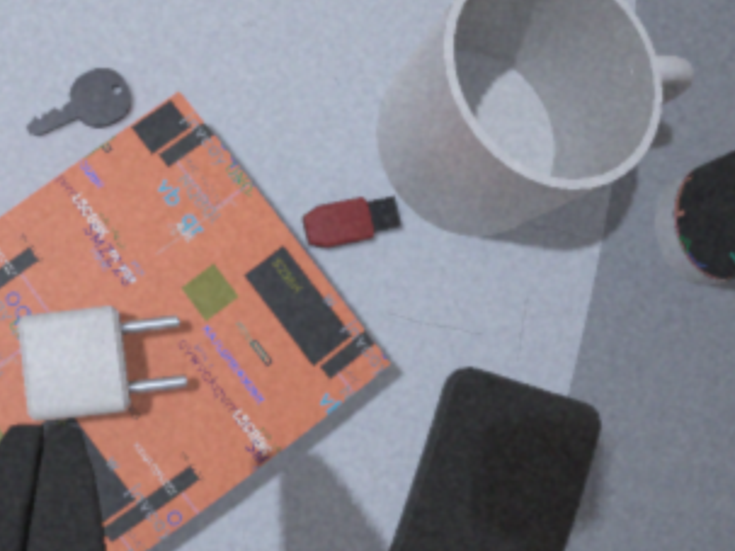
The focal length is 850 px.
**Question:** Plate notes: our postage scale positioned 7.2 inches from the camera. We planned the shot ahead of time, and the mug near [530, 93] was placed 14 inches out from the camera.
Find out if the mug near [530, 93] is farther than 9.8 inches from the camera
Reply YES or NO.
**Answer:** YES.

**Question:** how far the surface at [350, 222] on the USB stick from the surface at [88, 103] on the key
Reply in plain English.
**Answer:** 4.4 inches

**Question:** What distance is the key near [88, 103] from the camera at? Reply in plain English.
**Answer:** 12.1 inches from the camera.

